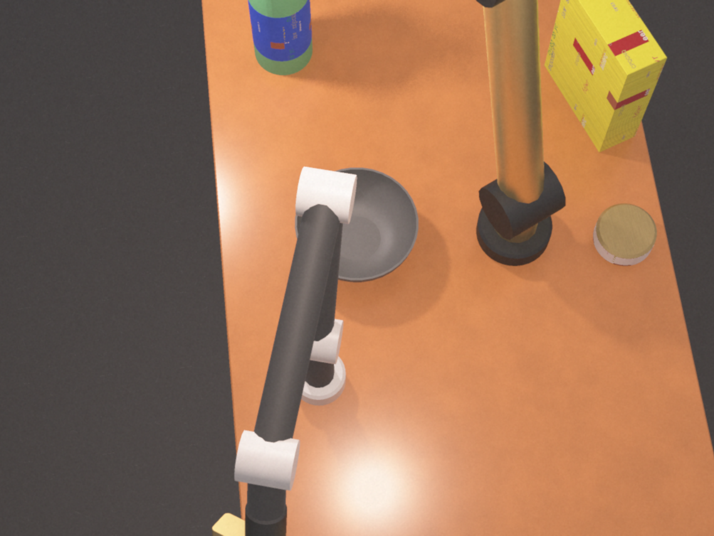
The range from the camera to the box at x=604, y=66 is 1.81 m.
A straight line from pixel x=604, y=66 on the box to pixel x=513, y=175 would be 0.22 m long.
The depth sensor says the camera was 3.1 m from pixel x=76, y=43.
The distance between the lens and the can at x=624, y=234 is 1.85 m.
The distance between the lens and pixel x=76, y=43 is 3.1 m.
